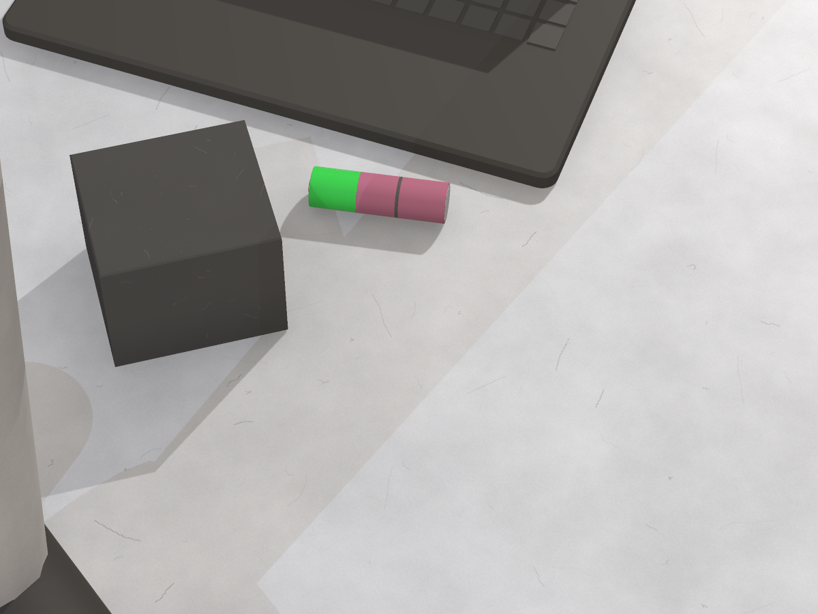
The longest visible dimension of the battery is 7.2 cm.
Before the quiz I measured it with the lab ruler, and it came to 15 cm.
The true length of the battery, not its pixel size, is 15 cm.
